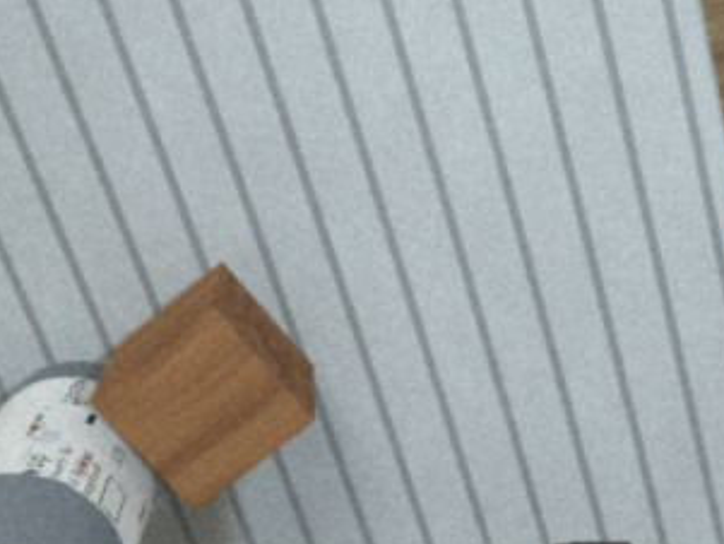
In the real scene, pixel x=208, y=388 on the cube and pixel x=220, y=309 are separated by 2.3 cm, point to point.
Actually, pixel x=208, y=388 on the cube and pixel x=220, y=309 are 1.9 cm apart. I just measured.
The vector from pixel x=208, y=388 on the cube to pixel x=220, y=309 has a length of 1.9 cm.
